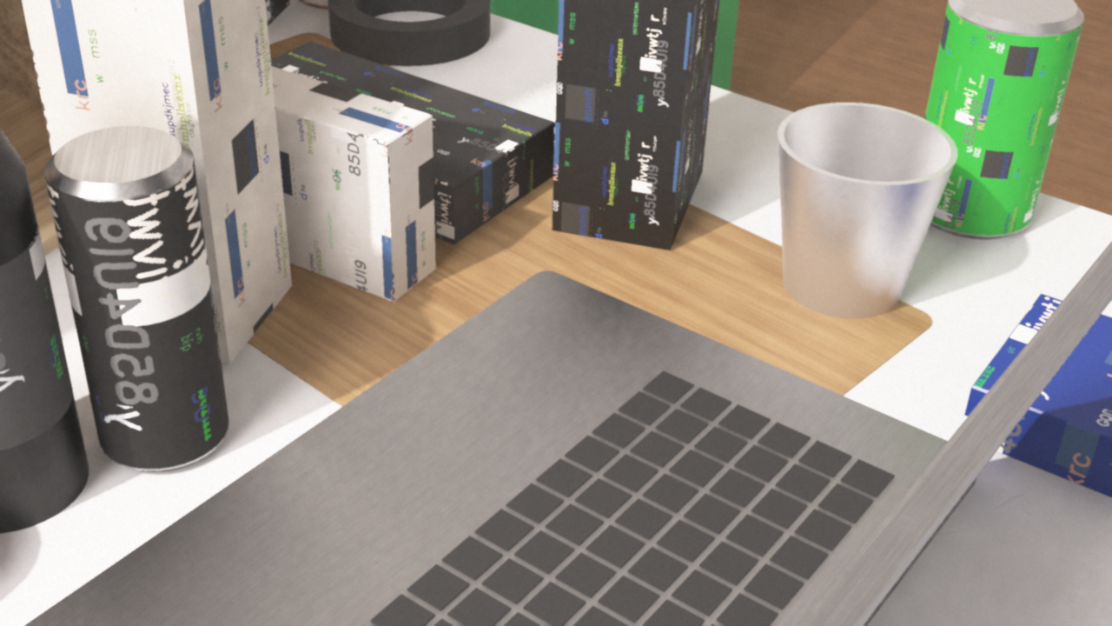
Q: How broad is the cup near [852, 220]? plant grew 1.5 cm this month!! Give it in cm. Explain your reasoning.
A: Distance from the camera ≈ 64.6 cm
Edge pixels: (780, 210), (935, 210)
Apparent size = 935 − 780 = 155 px
Focal length ≈ 1380 px
True size = distance from the camera × apparent size ÷ focal length = 64.6 × 155 ÷ 1380 = 7.3 cm
